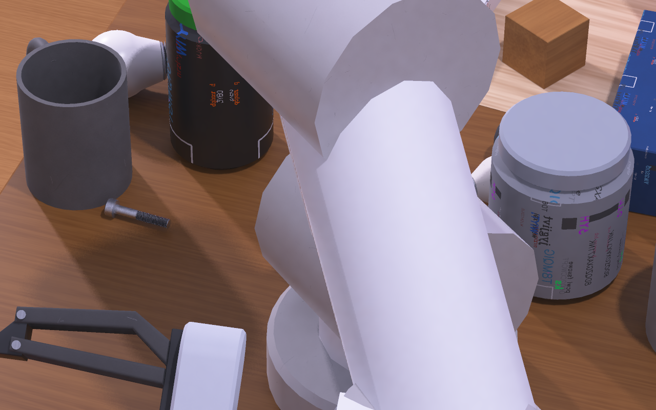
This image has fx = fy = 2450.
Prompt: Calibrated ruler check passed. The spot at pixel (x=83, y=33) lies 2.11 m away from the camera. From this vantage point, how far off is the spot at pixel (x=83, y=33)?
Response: 2.11 m

